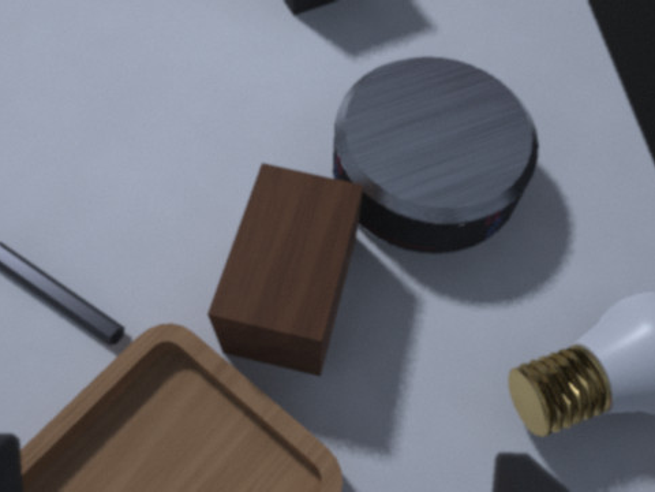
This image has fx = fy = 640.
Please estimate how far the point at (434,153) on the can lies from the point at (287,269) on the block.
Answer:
7.9cm
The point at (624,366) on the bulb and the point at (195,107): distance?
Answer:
21.6cm
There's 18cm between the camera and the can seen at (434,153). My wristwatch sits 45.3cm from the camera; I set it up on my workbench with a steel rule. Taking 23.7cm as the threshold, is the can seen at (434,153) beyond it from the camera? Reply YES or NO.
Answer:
NO
